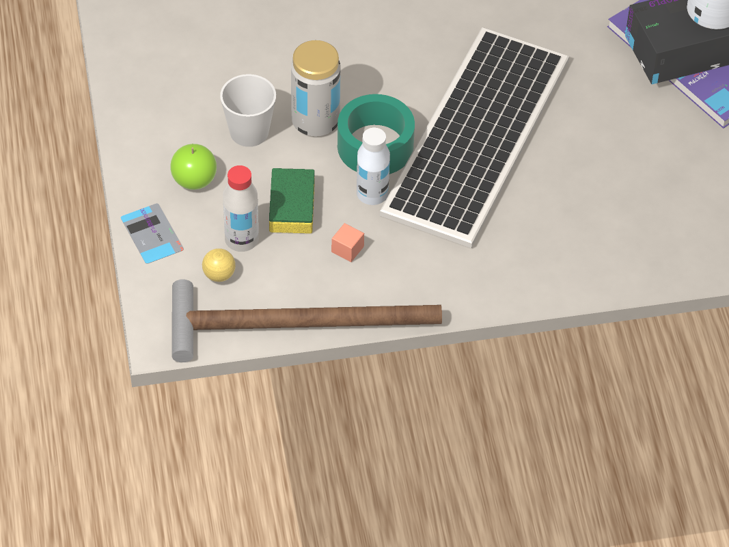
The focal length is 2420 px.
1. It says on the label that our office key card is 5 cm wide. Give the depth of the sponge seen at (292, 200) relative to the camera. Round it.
That's 315 cm.
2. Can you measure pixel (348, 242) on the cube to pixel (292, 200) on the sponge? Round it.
I get 10 cm.
